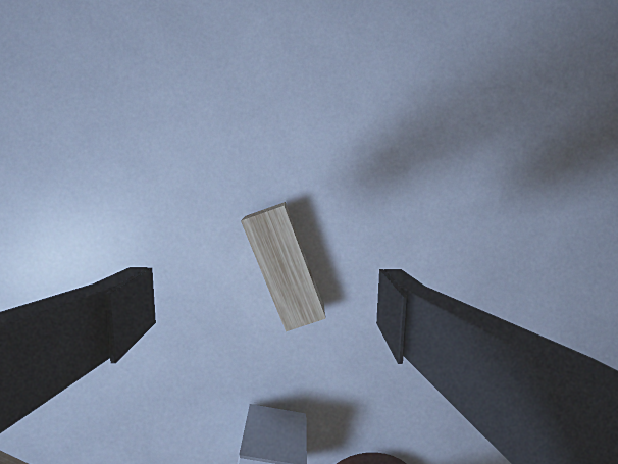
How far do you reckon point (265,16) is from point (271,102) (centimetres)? 5 centimeters
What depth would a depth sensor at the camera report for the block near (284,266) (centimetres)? 21.4 centimeters
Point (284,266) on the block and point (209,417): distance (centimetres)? 15.4 centimeters
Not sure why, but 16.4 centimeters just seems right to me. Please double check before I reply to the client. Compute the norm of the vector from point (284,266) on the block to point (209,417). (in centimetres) 15.4 centimeters
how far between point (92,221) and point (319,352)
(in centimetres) 19.4 centimeters
